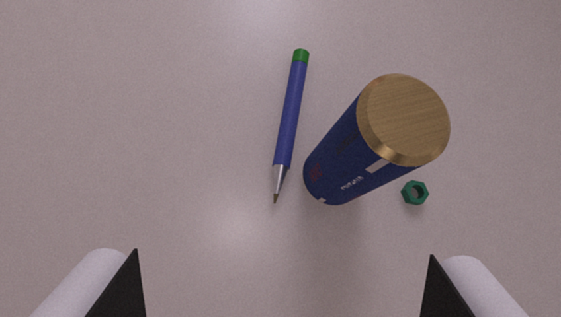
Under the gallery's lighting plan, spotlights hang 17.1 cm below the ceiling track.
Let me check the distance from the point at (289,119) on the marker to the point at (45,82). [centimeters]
20.3 cm
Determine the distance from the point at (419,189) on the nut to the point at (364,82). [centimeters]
11.4 cm
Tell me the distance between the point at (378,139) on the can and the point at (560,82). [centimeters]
33.5 cm
